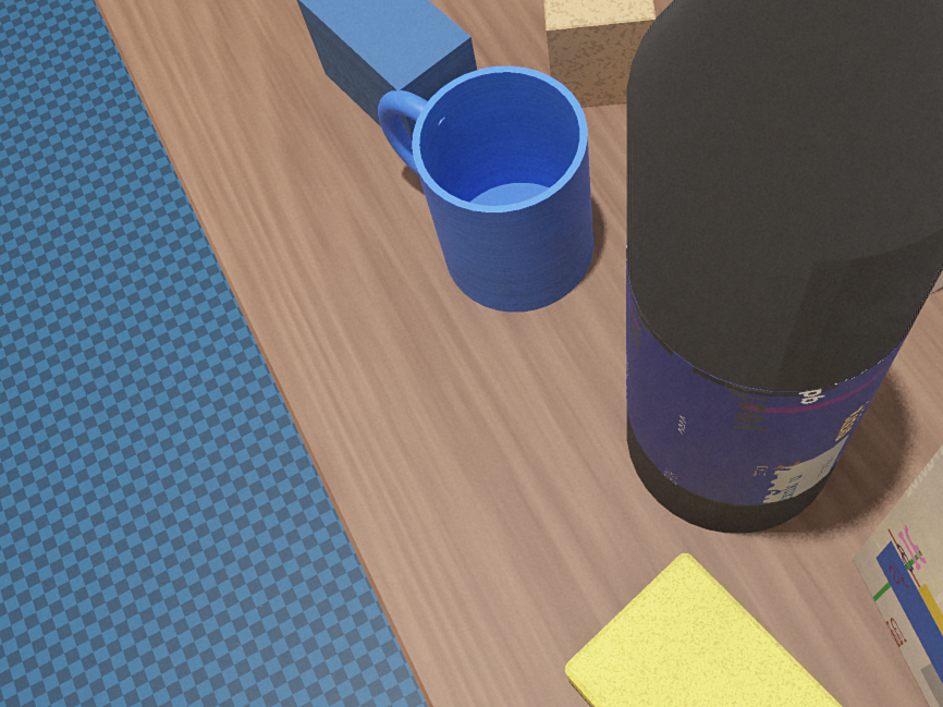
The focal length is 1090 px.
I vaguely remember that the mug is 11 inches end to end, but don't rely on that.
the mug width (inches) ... 2.6
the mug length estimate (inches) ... 4.3
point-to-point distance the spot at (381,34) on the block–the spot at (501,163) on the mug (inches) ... 3.2
